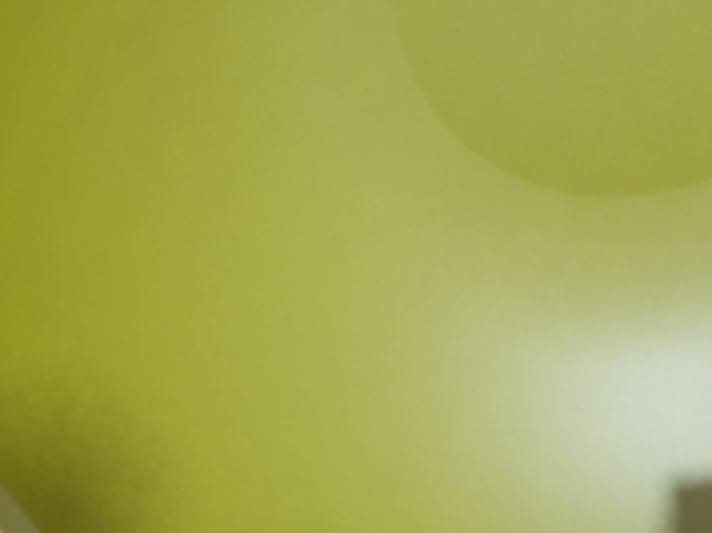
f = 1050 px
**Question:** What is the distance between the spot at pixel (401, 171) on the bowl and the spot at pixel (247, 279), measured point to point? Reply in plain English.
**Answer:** Somewhere around 1 inch.

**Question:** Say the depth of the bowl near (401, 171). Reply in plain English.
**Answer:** Around 5.5 inches.

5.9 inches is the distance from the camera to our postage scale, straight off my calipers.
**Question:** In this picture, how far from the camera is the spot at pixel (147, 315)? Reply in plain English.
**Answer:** That's 4.6 inches.

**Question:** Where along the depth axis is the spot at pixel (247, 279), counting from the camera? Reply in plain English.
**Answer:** Close to 5.1 inches.

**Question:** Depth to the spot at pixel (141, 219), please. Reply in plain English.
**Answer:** About 4.6 inches.

